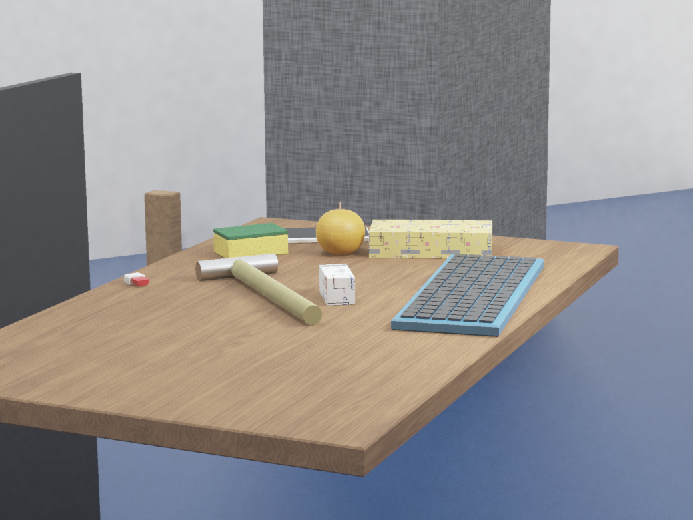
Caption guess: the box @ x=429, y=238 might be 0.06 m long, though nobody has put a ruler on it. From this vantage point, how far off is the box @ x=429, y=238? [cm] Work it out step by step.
Real span ≈ 17.2 cm
Edges: (369, 239), (491, 239)
Span in pixels = 491 - 369 = 122 px
Focal length ≈ 1700 px
Depth = focal length · real span / span in pixels = 1700 · 17.2 / 122 = 239.7 cm
